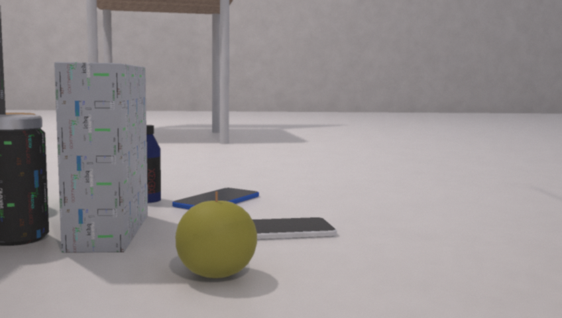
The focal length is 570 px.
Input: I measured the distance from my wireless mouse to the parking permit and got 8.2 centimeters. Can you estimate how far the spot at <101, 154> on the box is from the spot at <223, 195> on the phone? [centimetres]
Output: 32.2
